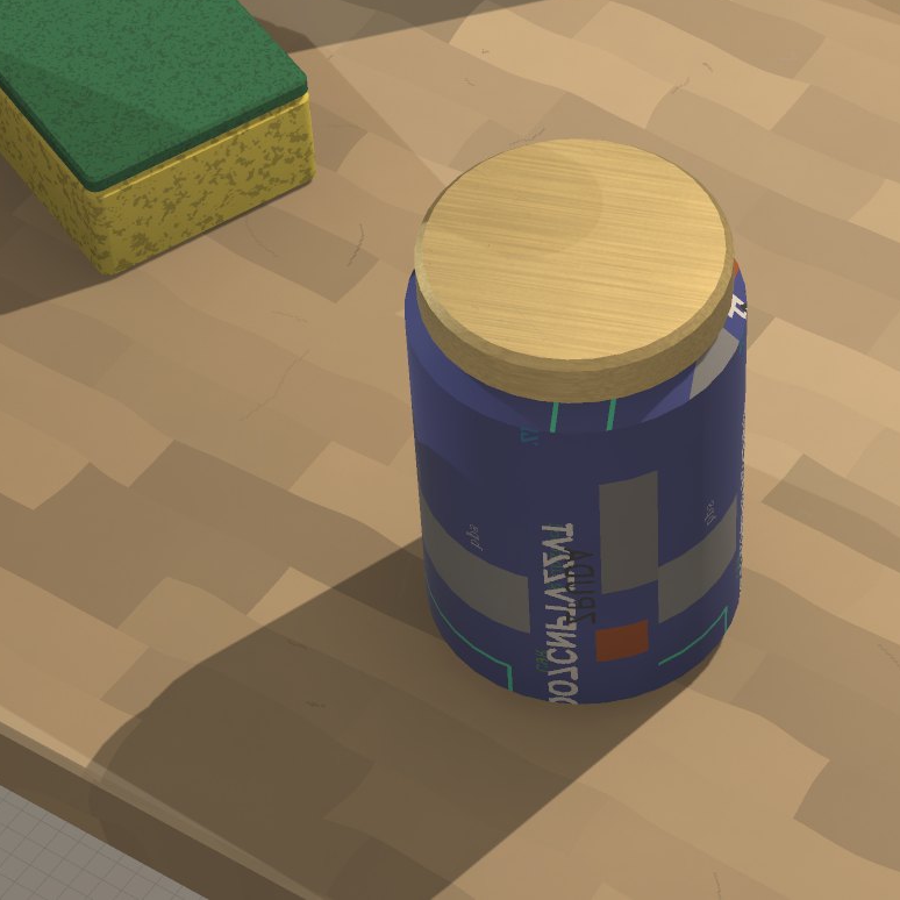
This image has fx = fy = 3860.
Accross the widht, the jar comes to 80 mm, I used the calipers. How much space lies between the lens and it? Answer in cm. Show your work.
Actual size ≈ 8.0 cm (as stated)
Edge pixels: (413, 421), (744, 421)
Size in pixels = 744 − 413 = 331 px
Depth = focal length × actual size / size in pixels = 3860 × 8.0 / 331 = 93.3 cm
